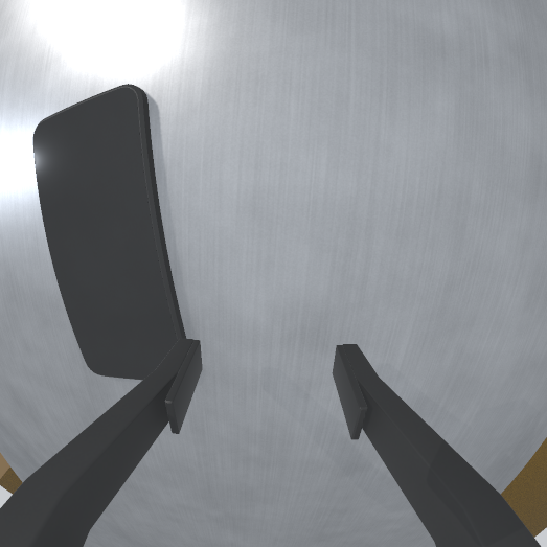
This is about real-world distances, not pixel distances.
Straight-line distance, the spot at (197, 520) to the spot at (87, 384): 7.3 inches.
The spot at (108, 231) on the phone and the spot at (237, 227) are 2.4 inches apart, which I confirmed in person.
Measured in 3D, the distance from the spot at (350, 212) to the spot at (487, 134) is 3.1 inches.
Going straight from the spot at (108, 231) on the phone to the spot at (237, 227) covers 2.4 inches.
